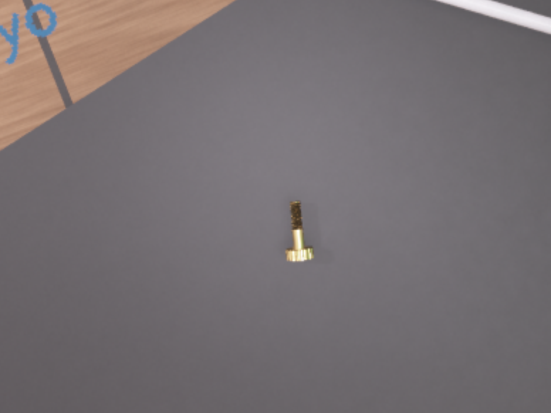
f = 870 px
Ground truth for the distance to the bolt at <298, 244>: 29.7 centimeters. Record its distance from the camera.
29.7 centimeters.
